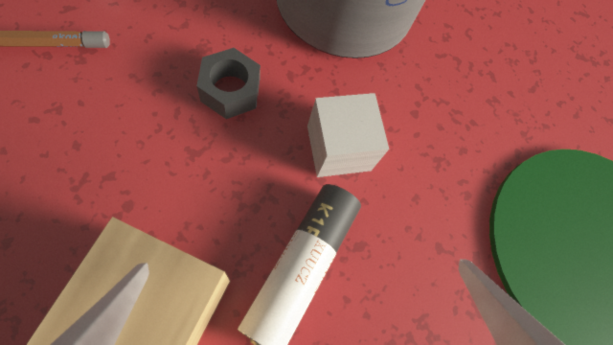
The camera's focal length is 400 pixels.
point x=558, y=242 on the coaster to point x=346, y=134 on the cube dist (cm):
11
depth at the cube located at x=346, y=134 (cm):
15.8
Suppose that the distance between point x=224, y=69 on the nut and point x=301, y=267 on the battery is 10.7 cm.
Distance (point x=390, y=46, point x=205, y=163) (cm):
11.8
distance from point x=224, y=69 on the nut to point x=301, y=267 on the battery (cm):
10.7
